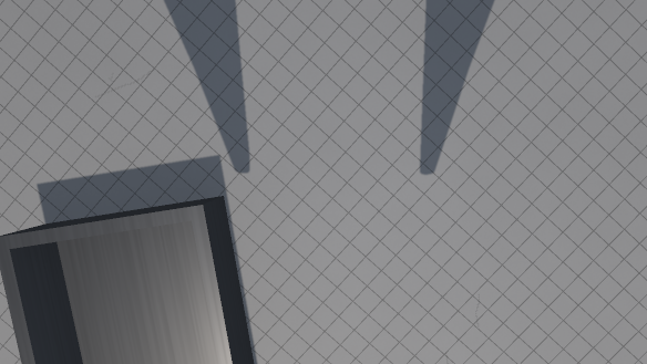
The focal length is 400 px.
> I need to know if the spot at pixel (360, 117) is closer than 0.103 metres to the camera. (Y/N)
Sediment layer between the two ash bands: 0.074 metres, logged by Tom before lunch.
N.
